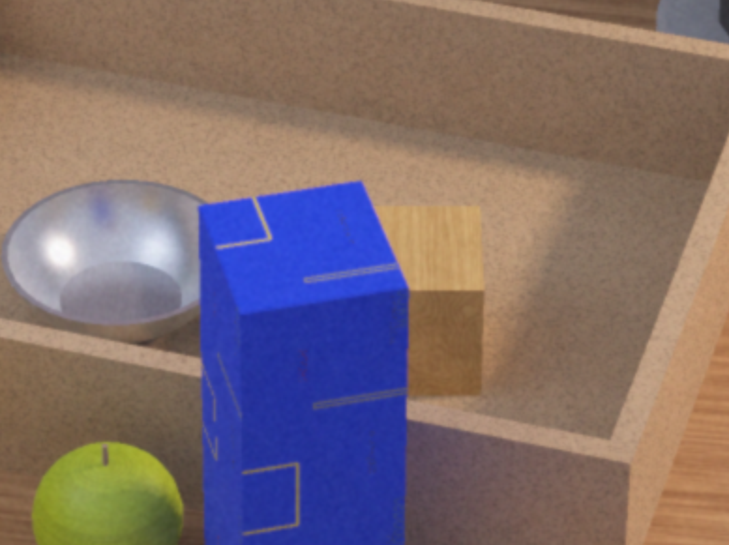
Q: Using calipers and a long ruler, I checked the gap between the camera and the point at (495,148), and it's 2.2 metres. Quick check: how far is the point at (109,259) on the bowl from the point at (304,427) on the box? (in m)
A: 0.34
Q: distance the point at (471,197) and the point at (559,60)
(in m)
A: 0.08
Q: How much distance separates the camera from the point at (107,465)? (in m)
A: 1.91
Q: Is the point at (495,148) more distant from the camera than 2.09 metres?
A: Yes
